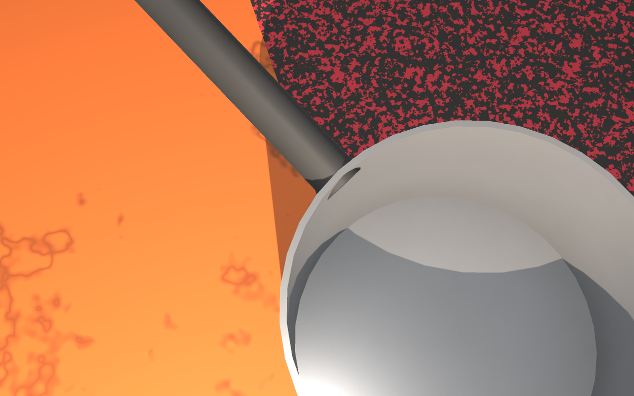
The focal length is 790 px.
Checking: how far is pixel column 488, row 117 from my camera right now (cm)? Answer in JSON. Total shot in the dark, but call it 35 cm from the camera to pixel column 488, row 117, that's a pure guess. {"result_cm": 46.1}
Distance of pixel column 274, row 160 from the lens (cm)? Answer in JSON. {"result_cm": 45}
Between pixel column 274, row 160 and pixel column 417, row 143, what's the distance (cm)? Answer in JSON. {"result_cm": 11}
